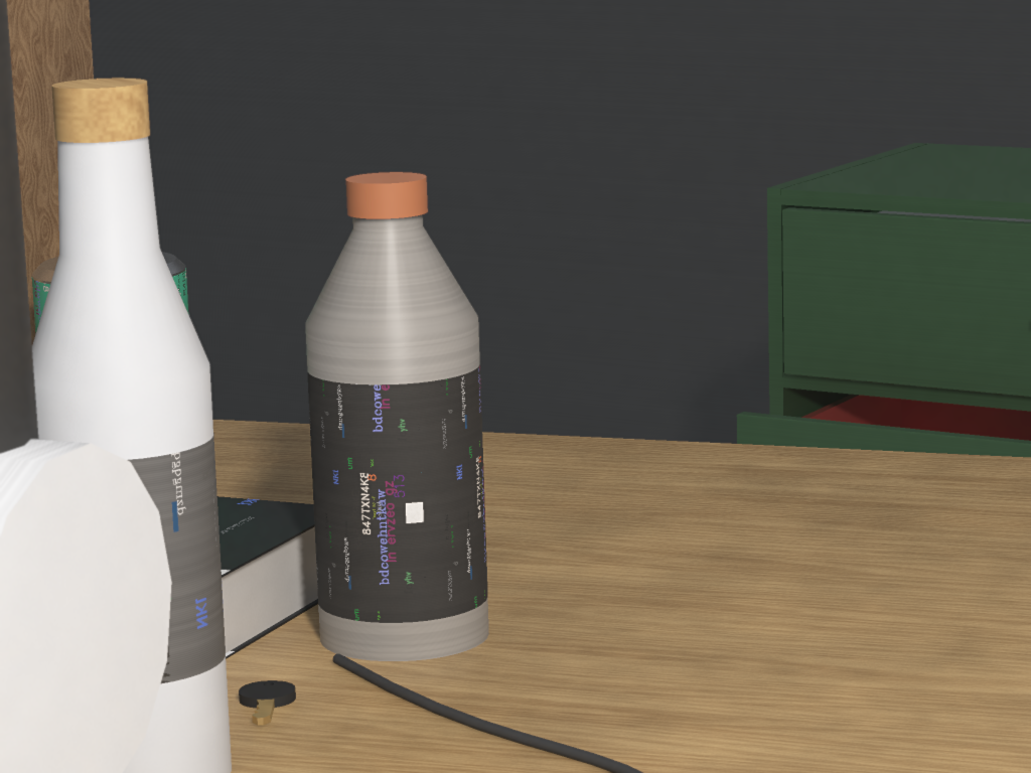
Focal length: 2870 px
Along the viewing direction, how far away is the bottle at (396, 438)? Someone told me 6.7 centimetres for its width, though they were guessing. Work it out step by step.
Real size ≈ 6.4 cm
Edge pixels: (310, 420), (481, 413)
Apparent size = √((481 − 310)² + (420 − 413)²) = 171 px
Distance = focal length × real size / apparent size = 2870 × 6.4 / 171 = 107.4 cm
